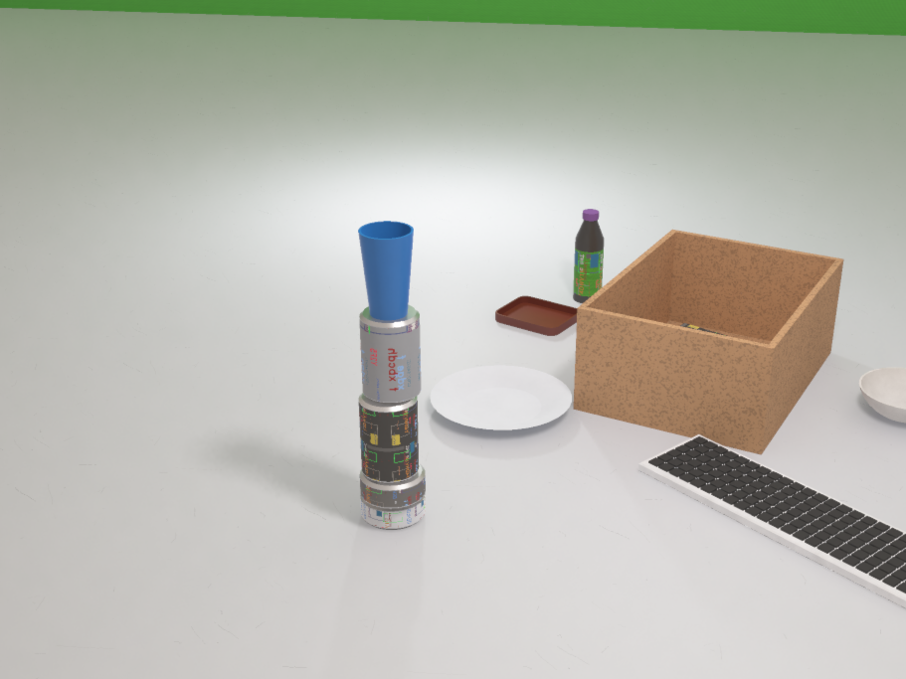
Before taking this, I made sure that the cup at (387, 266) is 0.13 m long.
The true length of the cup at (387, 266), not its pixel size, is 0.13 m.
